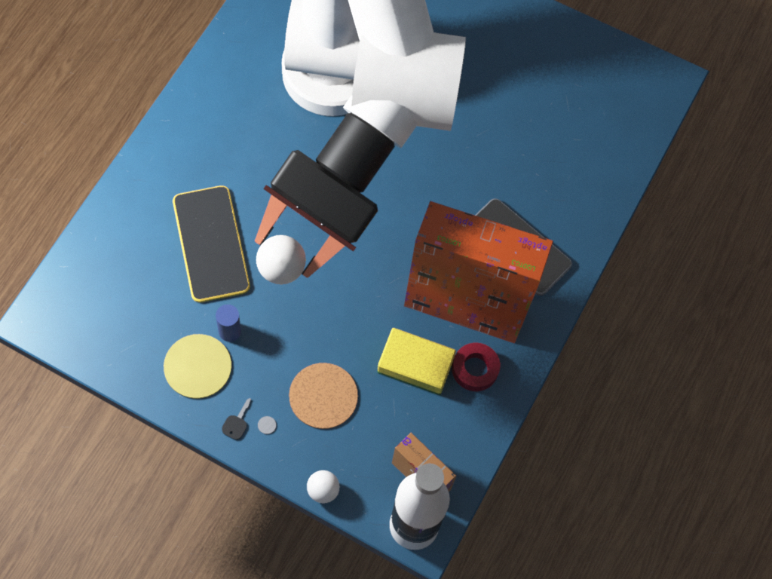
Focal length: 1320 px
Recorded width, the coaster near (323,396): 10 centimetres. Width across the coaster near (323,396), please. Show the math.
Real span = 10.0 cm (as stated)
No estimate is needed, so the answer is 10.0 cm.
